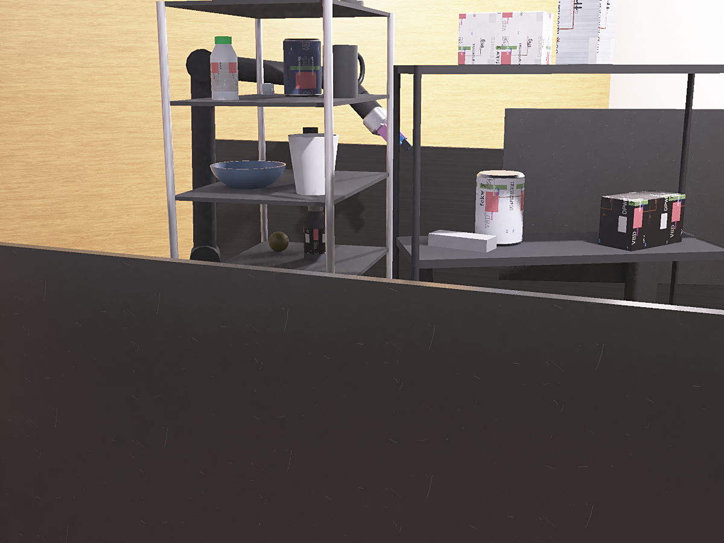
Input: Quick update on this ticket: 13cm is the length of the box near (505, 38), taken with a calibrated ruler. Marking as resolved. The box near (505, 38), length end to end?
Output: 13cm.
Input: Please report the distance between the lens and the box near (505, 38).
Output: 121cm.
